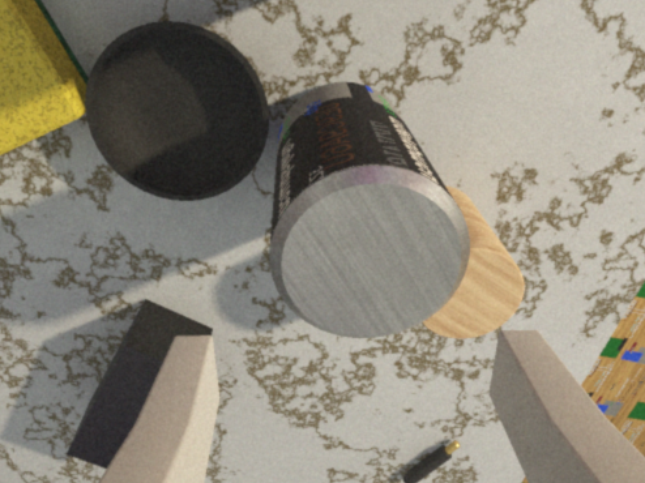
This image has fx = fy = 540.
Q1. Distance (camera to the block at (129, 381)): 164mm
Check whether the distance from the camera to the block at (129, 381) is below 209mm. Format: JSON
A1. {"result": true}

